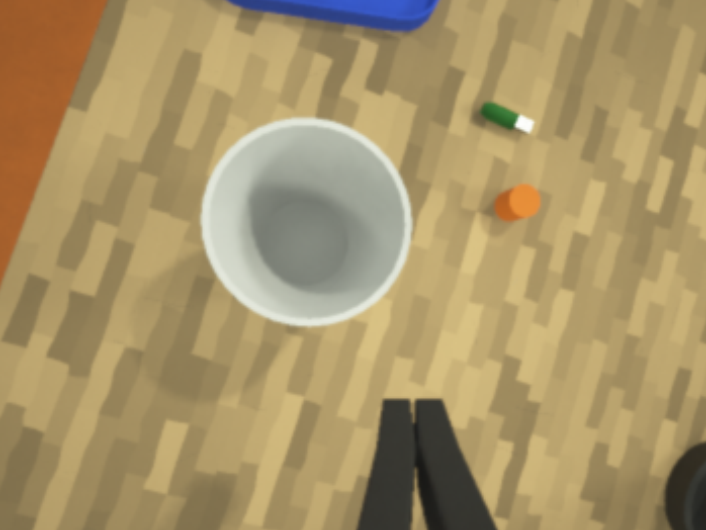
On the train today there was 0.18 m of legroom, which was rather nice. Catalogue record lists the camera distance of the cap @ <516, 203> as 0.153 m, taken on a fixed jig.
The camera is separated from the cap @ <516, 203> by 0.153 m.
